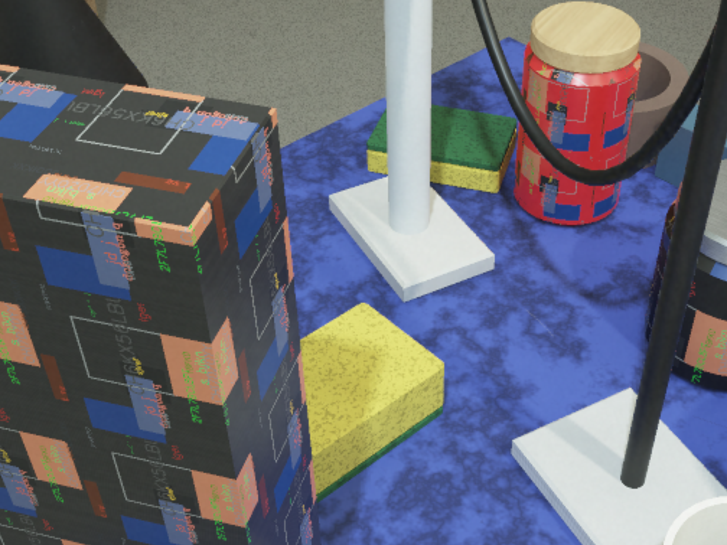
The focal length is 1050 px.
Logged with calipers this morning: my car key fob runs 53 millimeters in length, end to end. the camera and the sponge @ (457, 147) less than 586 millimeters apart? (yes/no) no
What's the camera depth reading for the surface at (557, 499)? approx. 503 millimeters
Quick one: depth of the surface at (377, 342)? approx. 548 millimeters
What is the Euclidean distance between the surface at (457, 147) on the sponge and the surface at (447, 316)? approx. 141 millimeters
